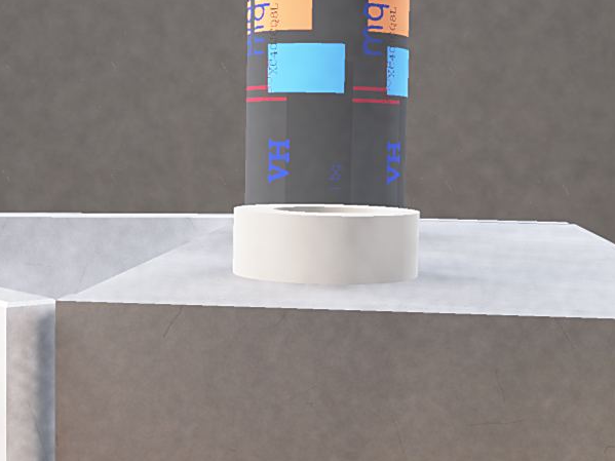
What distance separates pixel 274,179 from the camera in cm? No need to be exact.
48 cm

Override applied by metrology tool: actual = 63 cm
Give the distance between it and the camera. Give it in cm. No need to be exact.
63 cm

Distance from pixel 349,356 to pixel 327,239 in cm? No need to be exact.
7 cm

